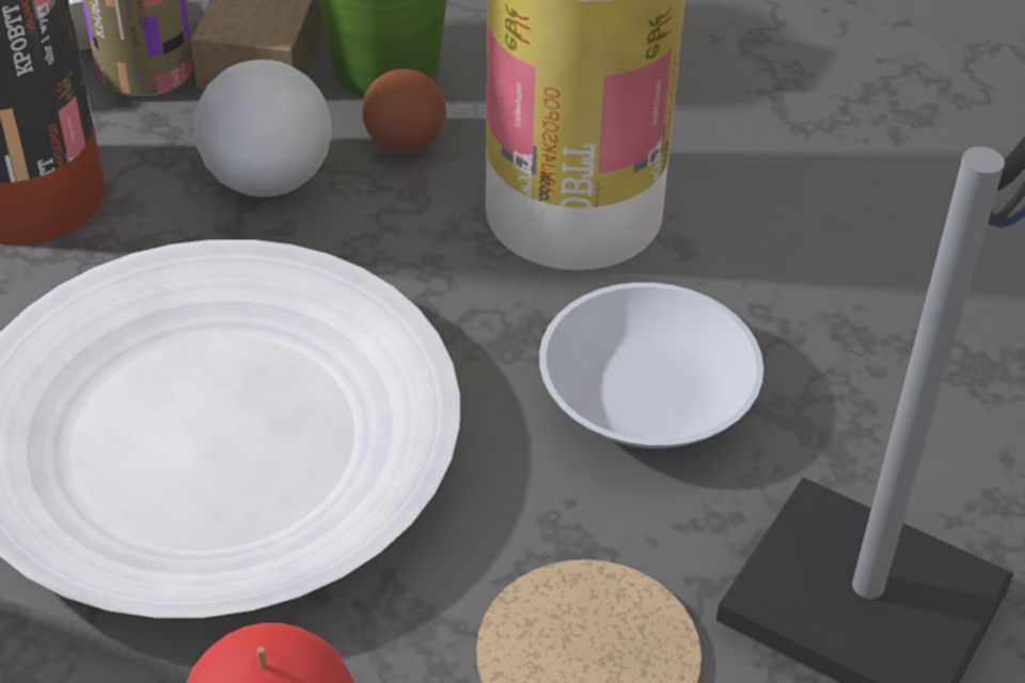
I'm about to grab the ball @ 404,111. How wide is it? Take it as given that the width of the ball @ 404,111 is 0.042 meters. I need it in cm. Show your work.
Actual size ≈ 4.2 cm (given)
No estimate is needed, so the answer is 4.2 cm.
